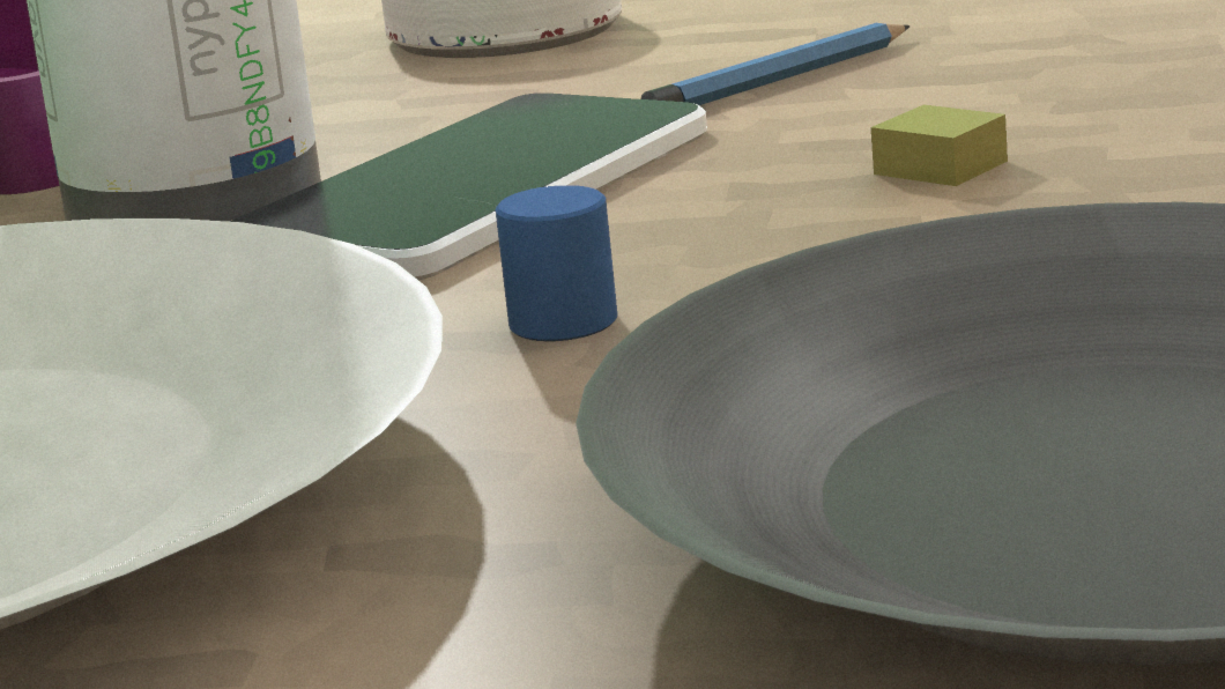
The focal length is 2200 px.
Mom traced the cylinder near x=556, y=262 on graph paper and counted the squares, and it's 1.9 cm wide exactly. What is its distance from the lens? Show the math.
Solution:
Real size: about 1.9 cm (given)
Endpoints: (502, 269), (611, 257)
Apparent size = sqrt((611 - 502)^2 + (269 - 257)^2) = 110 px
Distance from the camera = focal length * real size / apparent size = 2200 * 1.9 / 110 = 38.0 cm
